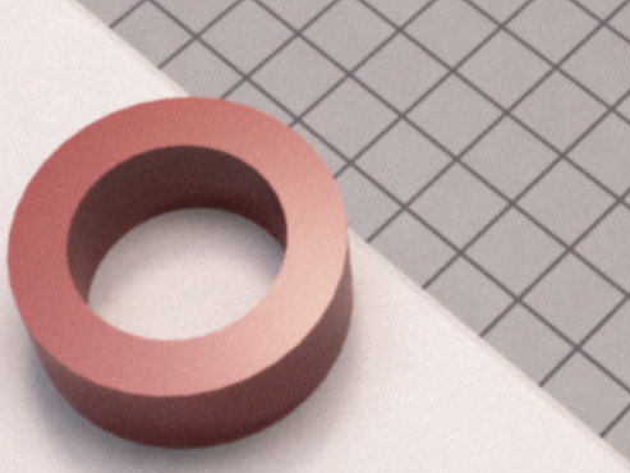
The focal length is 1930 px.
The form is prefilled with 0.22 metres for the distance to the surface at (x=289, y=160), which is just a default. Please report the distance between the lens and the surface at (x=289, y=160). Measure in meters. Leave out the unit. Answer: 0.285
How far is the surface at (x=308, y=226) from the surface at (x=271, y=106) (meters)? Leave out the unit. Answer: 1.01
